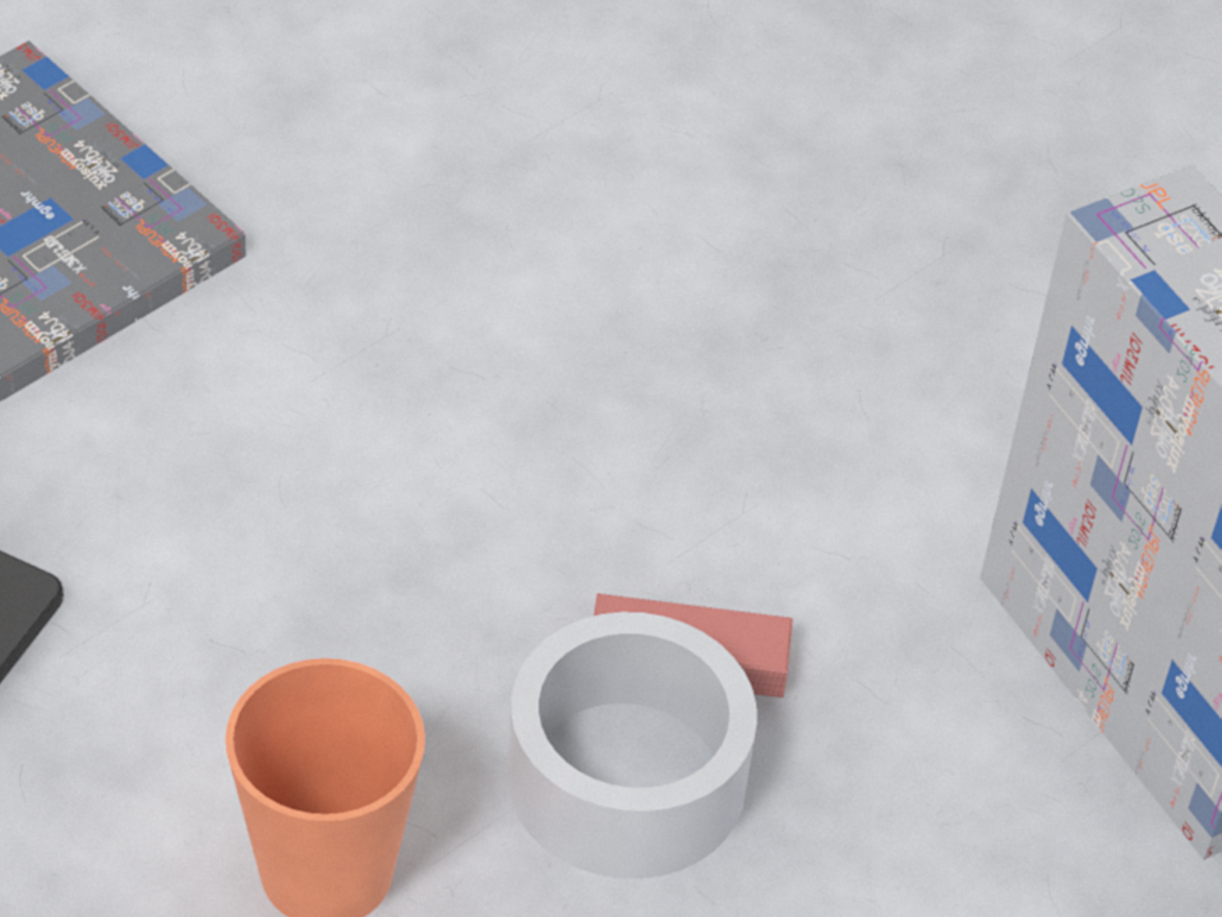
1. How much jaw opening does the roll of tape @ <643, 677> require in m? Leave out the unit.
0.1
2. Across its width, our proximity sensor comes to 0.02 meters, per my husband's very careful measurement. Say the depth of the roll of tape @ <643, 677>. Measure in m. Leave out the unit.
1.38
